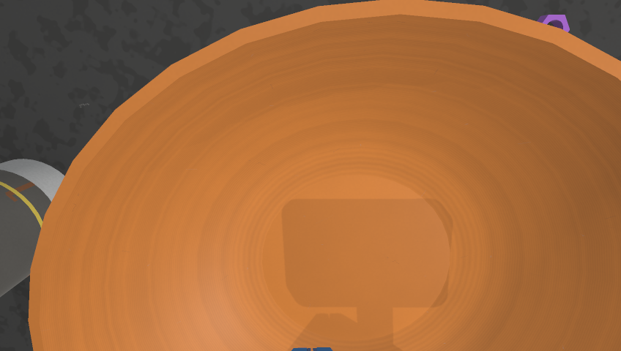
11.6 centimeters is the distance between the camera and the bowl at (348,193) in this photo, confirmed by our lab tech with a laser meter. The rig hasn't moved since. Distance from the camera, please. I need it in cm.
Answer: 11.6
